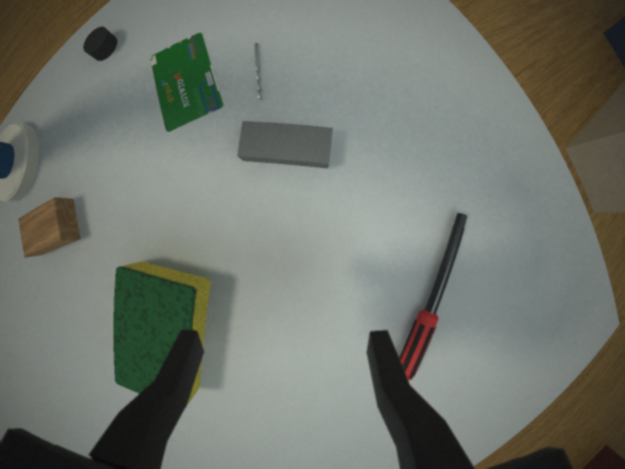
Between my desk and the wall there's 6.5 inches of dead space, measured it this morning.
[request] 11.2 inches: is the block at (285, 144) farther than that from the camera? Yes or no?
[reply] No
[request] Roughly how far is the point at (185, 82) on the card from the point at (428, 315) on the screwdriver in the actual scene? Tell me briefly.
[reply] Around 10.8 inches, point to point.
